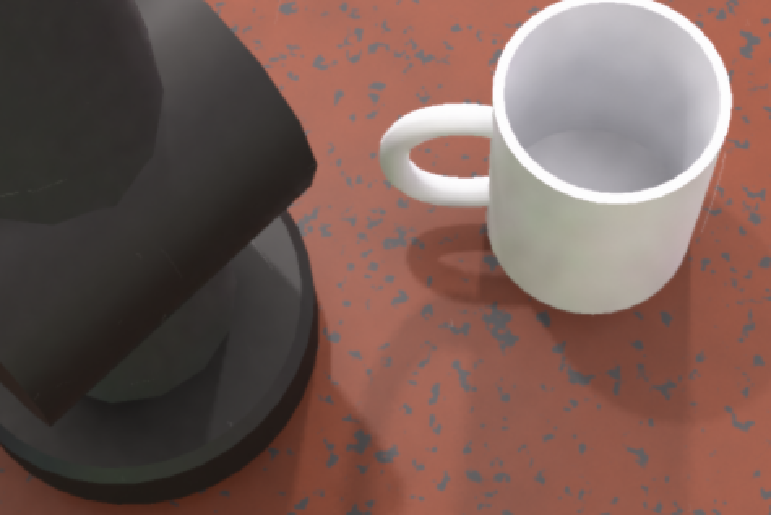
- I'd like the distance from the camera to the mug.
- The depth of the mug is 62 cm.
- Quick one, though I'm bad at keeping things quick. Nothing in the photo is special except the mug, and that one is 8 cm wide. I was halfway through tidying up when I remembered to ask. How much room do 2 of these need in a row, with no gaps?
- That would be 16 cm.
